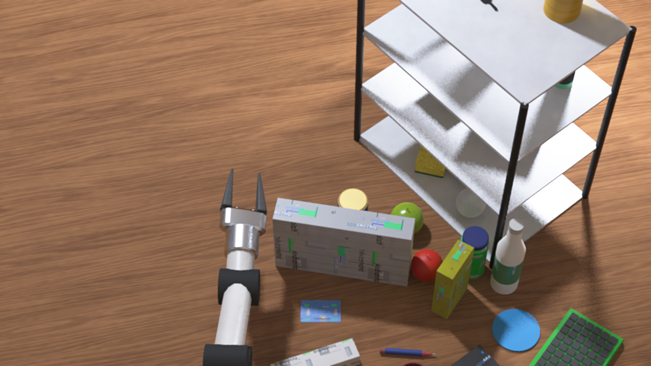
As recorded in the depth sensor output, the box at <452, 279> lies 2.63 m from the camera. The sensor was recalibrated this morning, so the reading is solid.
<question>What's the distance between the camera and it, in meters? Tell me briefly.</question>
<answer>2.63 m, going by the figure you gave.</answer>
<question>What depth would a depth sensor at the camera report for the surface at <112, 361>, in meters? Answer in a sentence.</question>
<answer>The camera is 2.71 m from the surface at <112, 361>.</answer>
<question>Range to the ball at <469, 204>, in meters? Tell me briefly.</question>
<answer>Depth: 2.86 m.</answer>
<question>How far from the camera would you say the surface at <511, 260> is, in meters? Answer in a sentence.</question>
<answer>The depth is 2.69 m.</answer>
